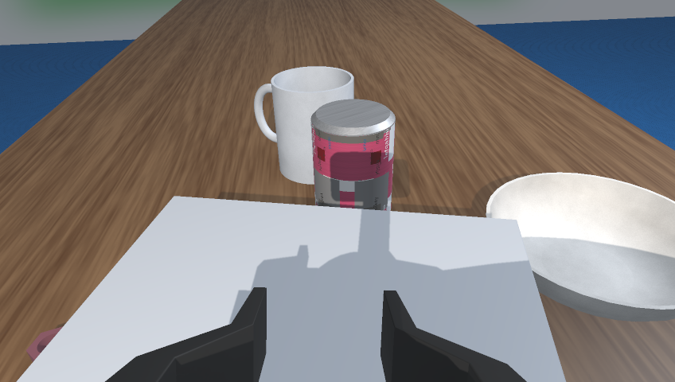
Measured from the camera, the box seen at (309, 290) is 242 millimeters away.
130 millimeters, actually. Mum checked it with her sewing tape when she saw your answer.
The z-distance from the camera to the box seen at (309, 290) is 130 millimeters.
